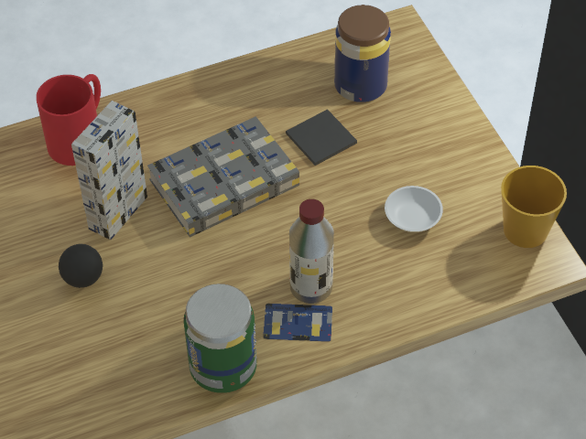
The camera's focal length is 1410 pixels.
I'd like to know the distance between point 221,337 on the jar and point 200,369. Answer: about 8 centimeters
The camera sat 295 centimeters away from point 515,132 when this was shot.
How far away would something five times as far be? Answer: 1475 centimeters
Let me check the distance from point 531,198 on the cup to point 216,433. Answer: about 89 centimeters
